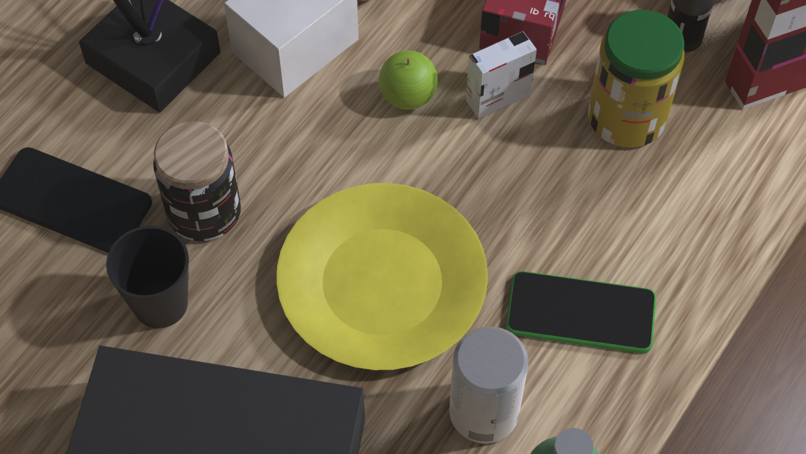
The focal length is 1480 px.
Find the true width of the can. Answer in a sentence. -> The physical width of the can comes out to 0.06 m.
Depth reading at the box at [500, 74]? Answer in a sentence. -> In camera coordinates, the box at [500, 74] has a depth of 1.52 m.
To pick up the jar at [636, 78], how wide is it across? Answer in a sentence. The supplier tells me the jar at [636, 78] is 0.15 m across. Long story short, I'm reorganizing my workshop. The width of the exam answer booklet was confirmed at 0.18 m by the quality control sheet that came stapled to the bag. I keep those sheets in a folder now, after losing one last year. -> The physical width of the jar at [636, 78] comes out to 0.15 m.
